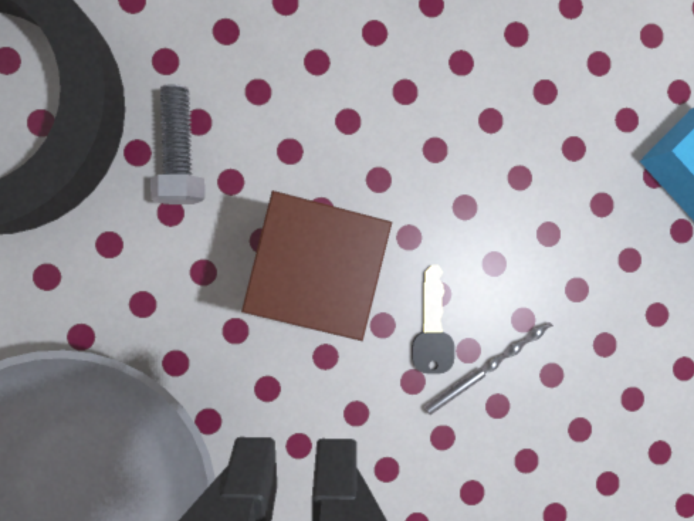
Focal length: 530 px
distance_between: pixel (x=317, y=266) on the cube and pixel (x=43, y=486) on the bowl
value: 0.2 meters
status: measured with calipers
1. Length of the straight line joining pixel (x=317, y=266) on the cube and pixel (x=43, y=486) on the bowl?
0.2 meters
